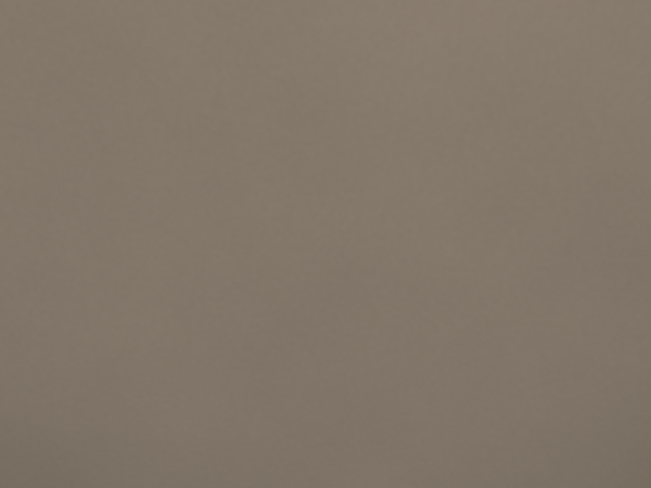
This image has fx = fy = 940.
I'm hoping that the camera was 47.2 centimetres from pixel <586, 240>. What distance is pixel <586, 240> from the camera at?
About 12 centimetres
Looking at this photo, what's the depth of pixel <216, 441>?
About 13.7 centimetres
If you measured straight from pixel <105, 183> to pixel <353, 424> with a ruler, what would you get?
About 4.9 centimetres
